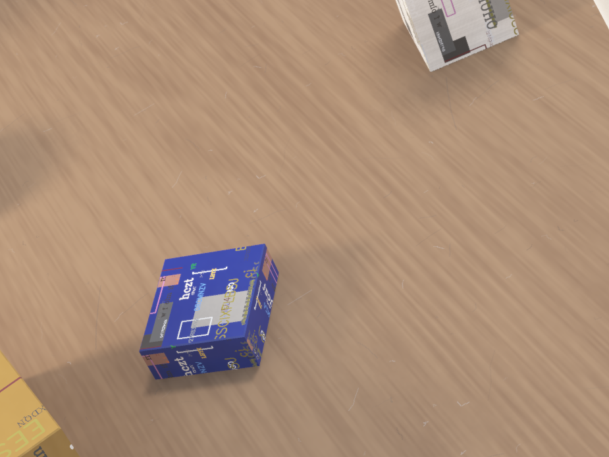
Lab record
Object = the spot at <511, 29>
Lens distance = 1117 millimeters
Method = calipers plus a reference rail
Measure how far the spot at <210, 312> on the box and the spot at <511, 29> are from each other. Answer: 311 millimeters.
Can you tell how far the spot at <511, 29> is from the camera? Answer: 1117 millimeters.
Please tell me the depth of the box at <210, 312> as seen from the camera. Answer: 974 millimeters.
